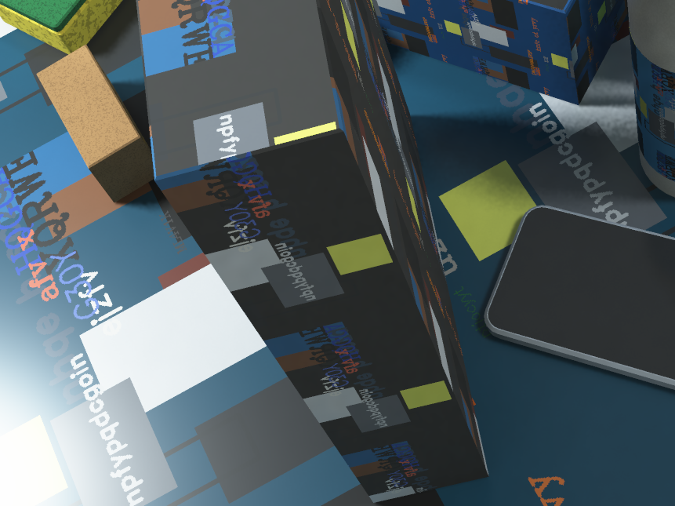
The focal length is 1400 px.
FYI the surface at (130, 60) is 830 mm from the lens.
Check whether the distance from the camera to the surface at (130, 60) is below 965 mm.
Yes.
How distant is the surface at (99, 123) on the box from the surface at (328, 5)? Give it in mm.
About 343 mm.
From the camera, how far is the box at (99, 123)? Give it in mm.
About 763 mm.
